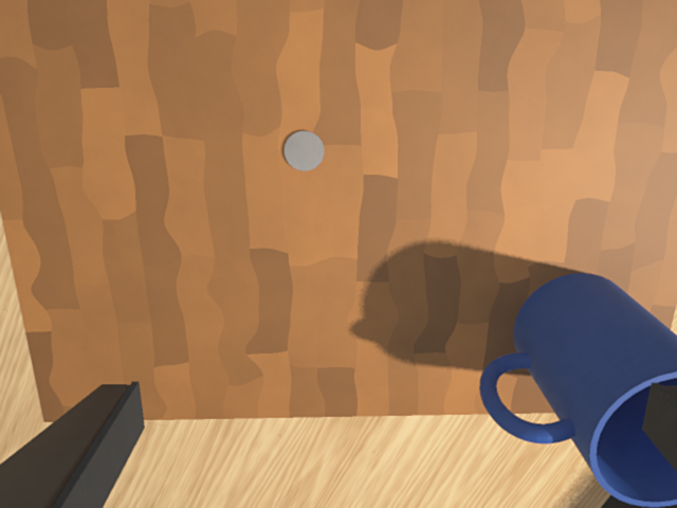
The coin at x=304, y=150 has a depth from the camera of 33.2 centimetres.
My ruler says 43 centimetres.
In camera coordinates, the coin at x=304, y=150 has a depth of 43 centimetres.
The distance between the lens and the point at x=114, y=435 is 12.6 centimetres.
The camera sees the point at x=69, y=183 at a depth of 43.5 centimetres.
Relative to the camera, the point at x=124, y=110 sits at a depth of 41.8 centimetres.
